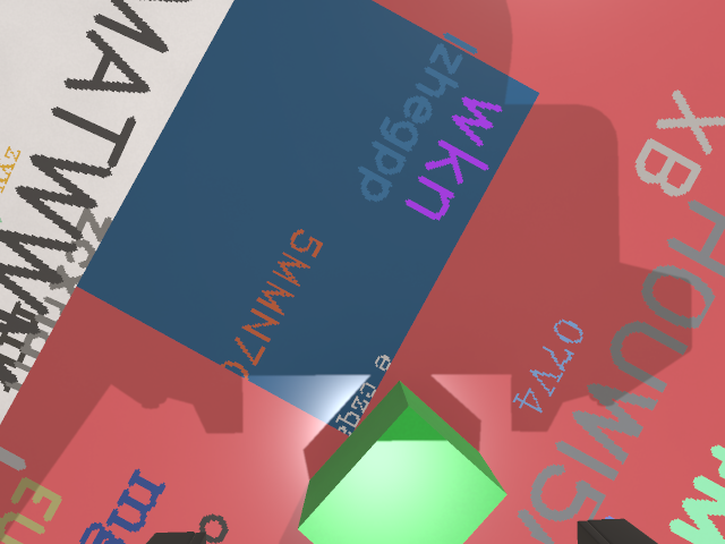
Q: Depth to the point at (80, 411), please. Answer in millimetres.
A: 180
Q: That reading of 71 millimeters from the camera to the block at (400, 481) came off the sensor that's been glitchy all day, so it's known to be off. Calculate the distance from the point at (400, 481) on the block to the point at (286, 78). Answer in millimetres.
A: 117
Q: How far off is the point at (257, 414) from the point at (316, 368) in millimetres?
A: 22
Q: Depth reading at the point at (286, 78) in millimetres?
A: 181
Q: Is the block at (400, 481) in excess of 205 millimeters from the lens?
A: no
